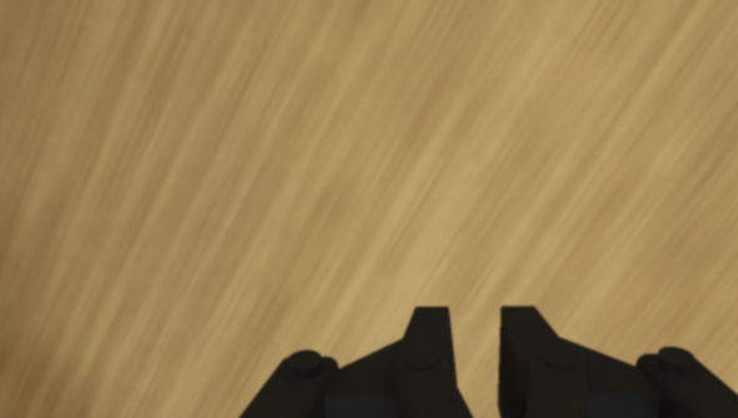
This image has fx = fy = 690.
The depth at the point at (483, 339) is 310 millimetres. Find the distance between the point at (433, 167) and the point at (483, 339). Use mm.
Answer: about 85 millimetres
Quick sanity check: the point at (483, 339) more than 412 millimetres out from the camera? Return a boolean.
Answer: false
